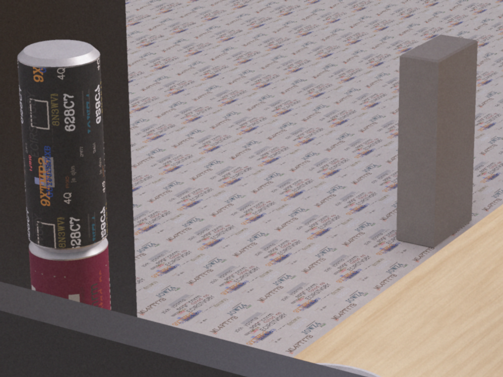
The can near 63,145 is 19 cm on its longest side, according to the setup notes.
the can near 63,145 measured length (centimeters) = 19
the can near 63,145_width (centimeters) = 7
